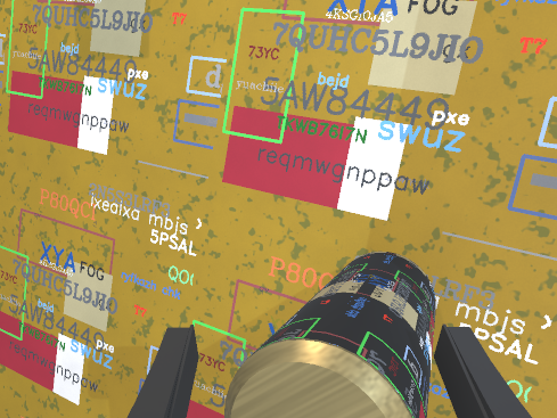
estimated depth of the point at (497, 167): 0.2 metres
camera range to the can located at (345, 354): 0.1 metres
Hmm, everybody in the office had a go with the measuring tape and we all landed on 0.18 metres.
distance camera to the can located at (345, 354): 0.18 metres
